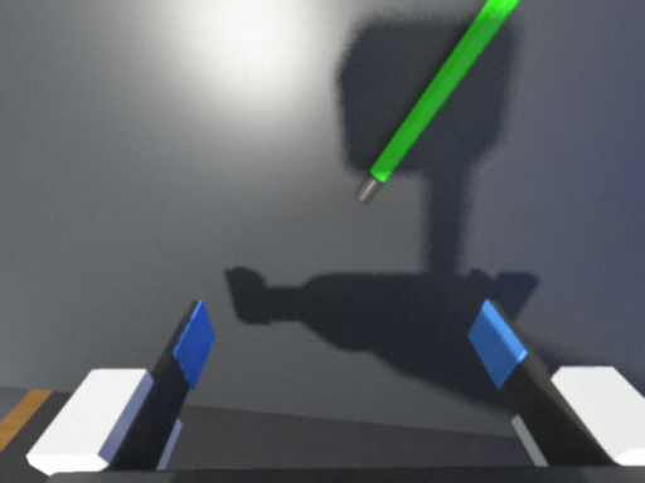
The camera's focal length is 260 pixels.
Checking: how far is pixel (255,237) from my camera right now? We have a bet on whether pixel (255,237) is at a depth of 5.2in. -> 4.5in.
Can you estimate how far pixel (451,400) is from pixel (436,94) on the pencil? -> Looks like 8.3in.
